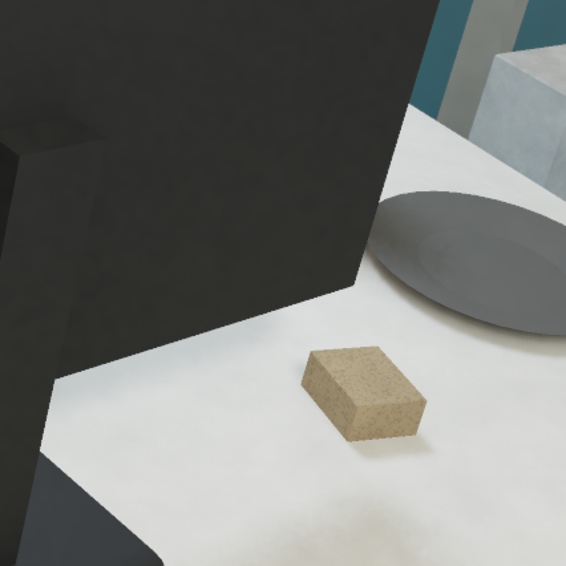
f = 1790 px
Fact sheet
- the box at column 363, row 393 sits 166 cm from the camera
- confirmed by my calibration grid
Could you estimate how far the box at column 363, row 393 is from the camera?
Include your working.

Depth = 166.0 cm, as given
Answer: 166.0 cm
